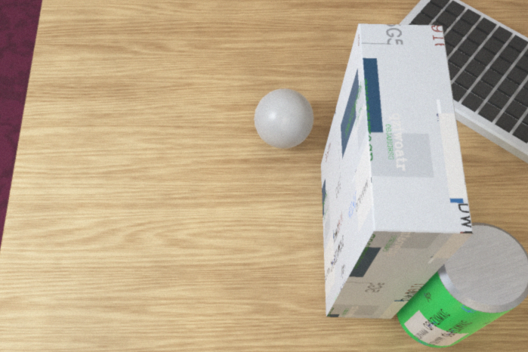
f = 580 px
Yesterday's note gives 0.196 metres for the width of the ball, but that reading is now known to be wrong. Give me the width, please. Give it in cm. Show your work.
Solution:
Depth: about 54.2 cm
Edges: (254, 118), (313, 118)
Size in pixels = 313 - 254 = 59 px
Real size = depth * size in pixels / focal length = 54.2 * 59 / 580 = 5.5 cm
